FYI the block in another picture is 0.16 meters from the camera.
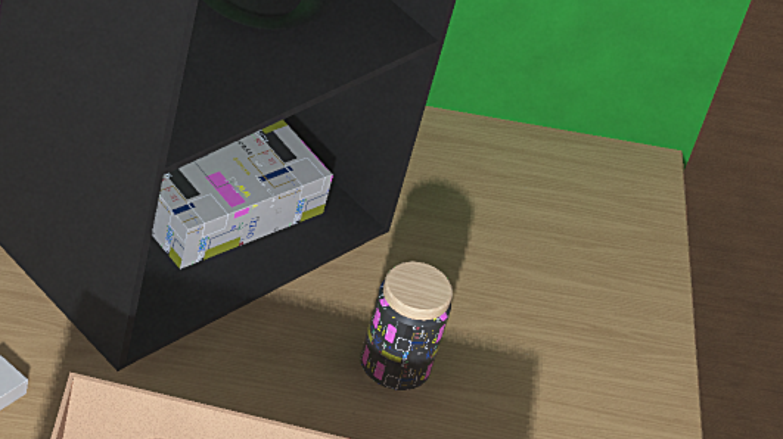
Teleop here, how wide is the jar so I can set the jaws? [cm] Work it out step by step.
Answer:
Distance from the camera ≈ 250.8 cm
Endpoints: (371, 315), (441, 335)
Size in pixels = √((441 − 371)² + (335 − 315)²) = 73 px
Focal length ≈ 2540 px
True size = distance from the camera × size in pixels ÷ focal length = 250.8 × 73 ÷ 2540 = 7.2 cm
